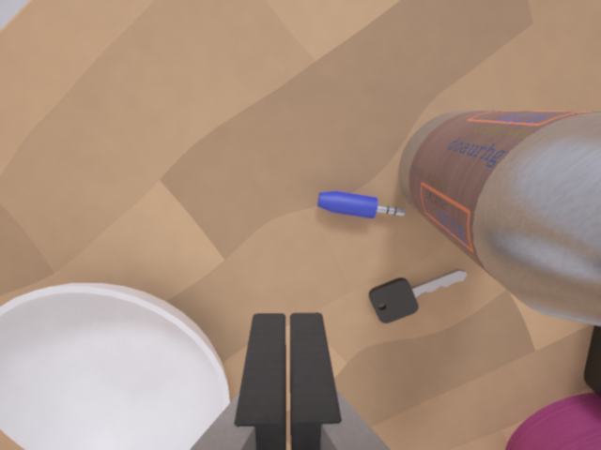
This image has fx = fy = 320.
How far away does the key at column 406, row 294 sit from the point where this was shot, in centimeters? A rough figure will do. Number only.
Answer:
16
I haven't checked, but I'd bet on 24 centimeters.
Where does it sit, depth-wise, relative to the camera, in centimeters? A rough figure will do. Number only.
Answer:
16
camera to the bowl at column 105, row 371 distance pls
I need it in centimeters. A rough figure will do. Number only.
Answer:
18
